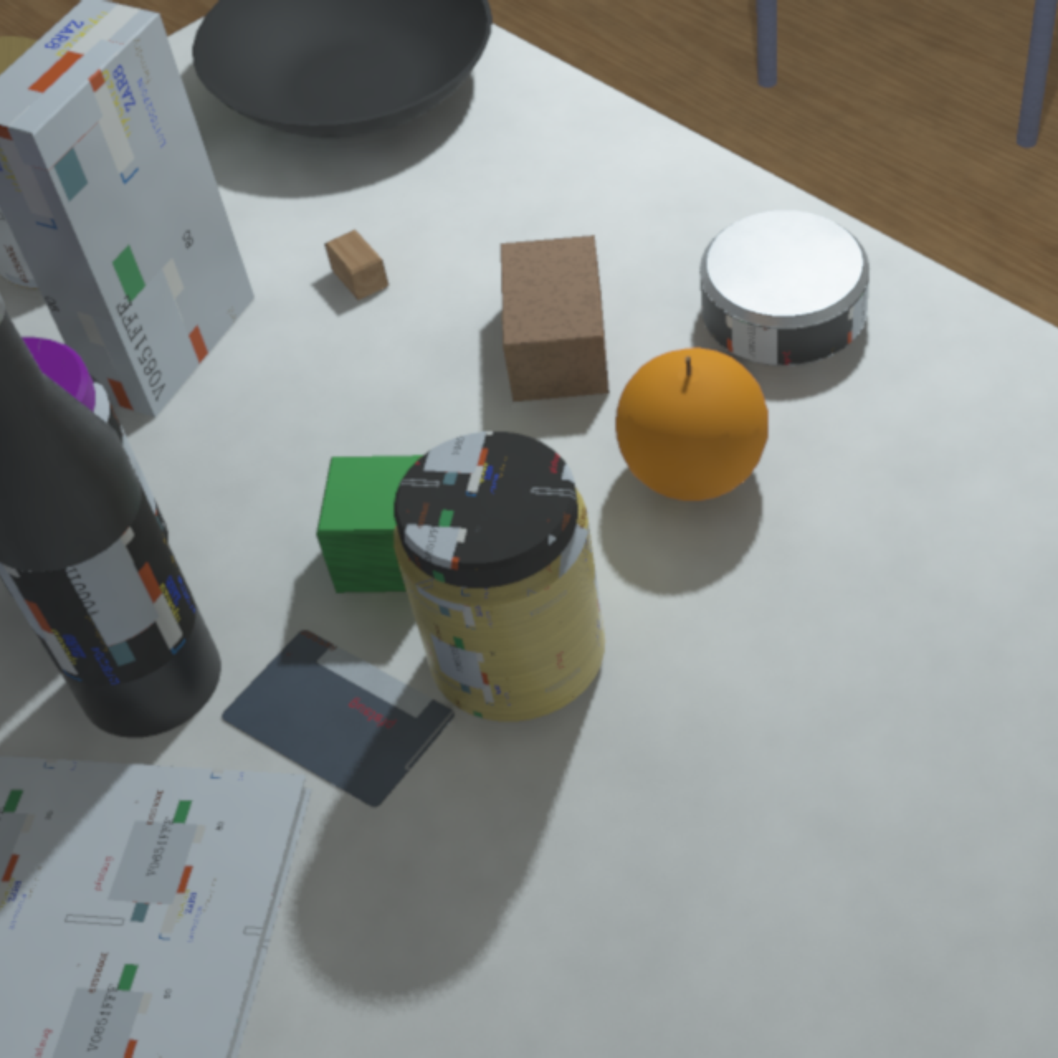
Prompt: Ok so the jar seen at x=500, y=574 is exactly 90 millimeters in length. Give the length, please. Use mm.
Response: 90 millimeters

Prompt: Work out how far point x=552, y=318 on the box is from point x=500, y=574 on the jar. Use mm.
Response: about 156 millimeters

